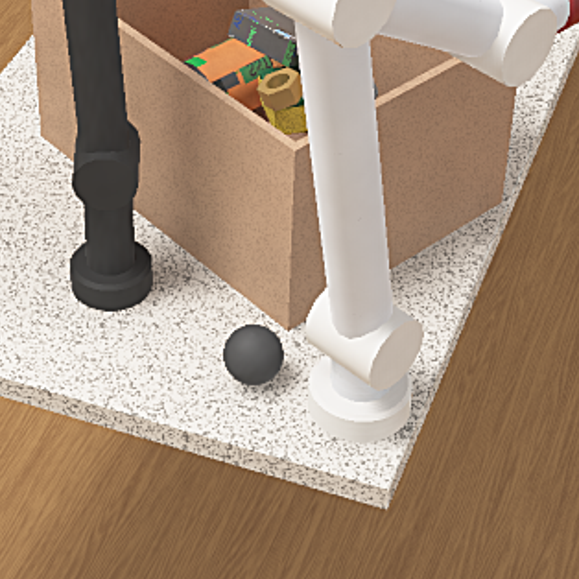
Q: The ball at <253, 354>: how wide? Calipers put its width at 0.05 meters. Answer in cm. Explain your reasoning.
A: Physical span = 5.0 cm (from the question)
No estimate is needed, so the answer is 5.0 cm.
